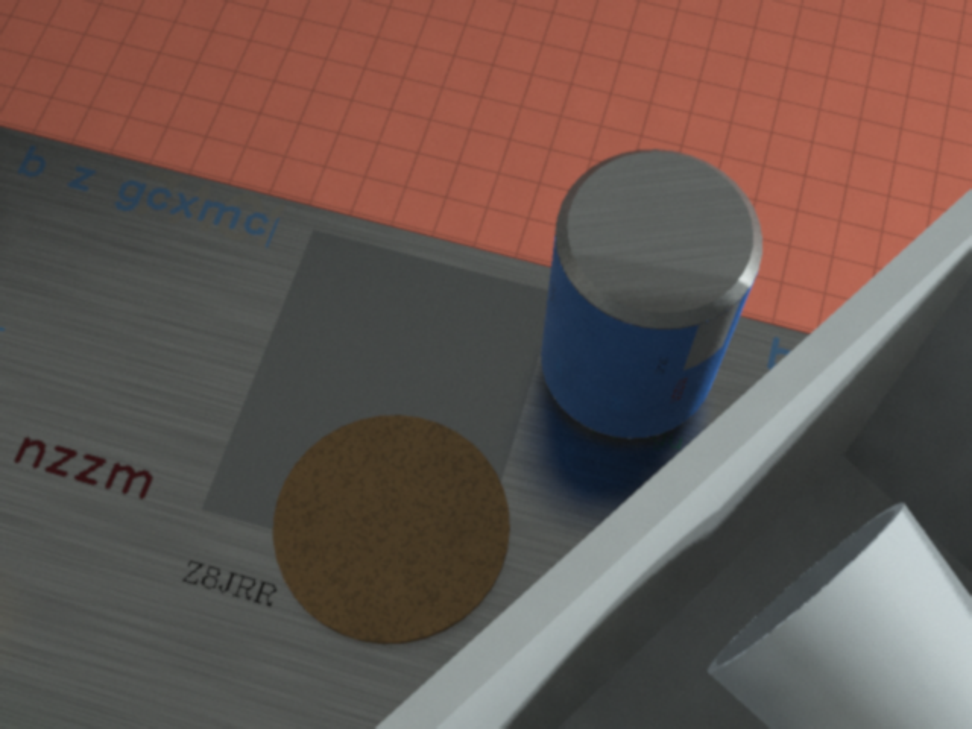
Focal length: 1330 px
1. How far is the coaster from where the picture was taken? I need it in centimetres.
53.2cm.
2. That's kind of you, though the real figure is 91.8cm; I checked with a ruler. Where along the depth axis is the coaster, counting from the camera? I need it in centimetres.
91.8cm.
